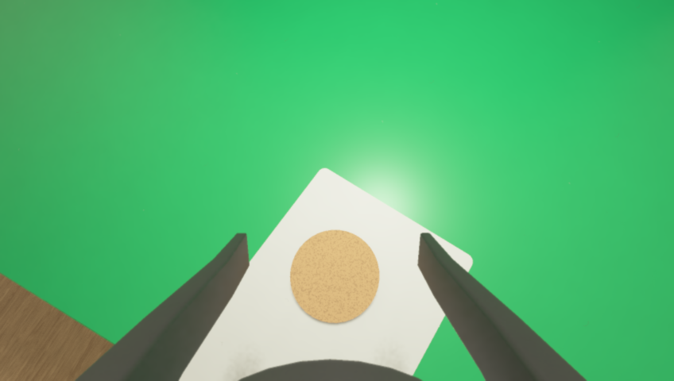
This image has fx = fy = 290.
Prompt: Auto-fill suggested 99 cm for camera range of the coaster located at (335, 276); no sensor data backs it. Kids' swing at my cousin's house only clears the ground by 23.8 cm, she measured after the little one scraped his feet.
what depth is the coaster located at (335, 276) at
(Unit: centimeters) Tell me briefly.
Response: Maybe 31.3 cm.

